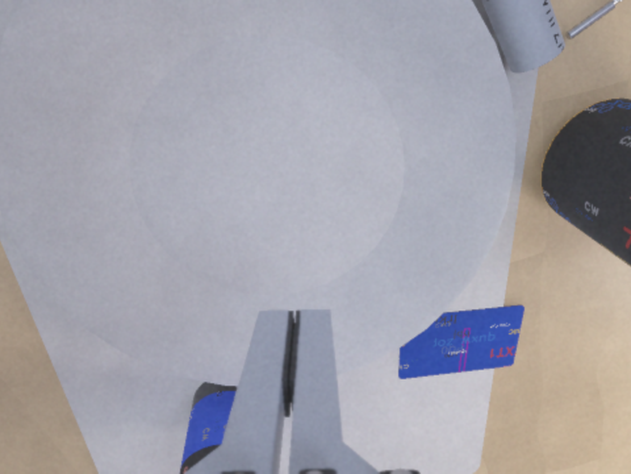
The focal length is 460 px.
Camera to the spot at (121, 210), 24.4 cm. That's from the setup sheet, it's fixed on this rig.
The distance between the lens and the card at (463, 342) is 31.6 cm.
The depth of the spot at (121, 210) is 24.4 cm.
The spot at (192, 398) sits 31.4 cm from the camera.
